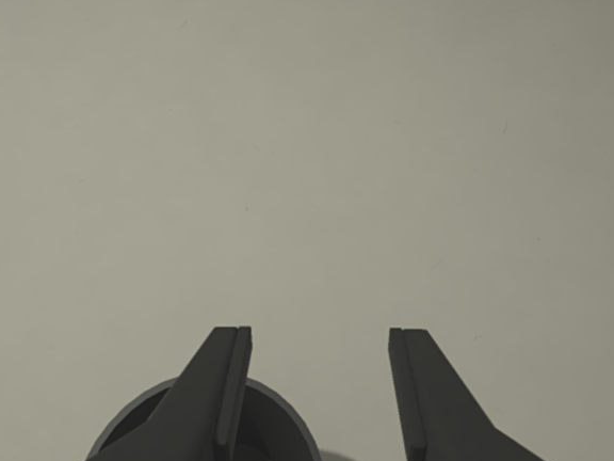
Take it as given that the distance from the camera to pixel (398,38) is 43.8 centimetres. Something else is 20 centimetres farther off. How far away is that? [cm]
63.8 centimetres
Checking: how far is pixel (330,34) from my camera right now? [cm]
about 43.9 centimetres
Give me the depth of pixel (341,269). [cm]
about 32.7 centimetres
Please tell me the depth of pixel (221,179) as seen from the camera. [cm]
about 36.1 centimetres
